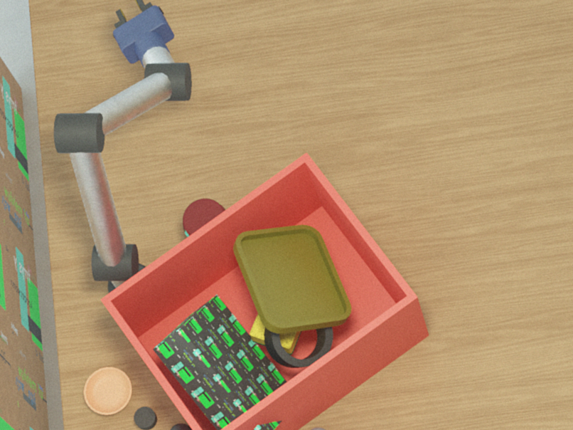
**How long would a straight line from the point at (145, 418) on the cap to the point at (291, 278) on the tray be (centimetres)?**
35

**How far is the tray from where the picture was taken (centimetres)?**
369

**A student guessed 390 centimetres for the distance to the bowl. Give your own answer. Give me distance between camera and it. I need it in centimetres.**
384

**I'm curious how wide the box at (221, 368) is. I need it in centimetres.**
17

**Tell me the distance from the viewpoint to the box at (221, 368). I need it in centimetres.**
364

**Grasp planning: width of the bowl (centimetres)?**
8

